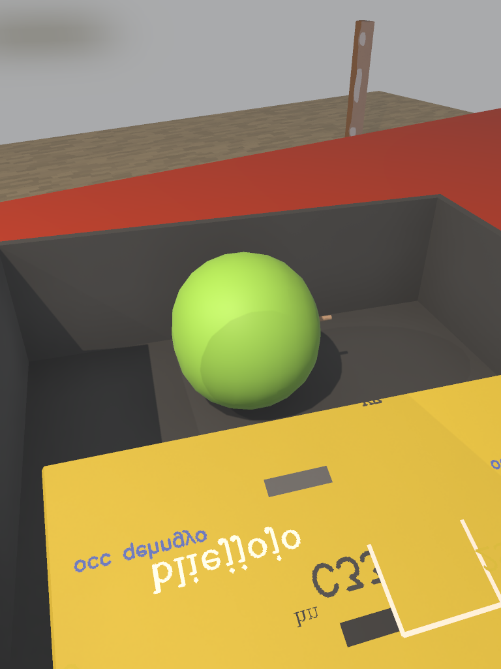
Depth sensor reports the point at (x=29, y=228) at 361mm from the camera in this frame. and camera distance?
No need to estimate: it's 361mm.

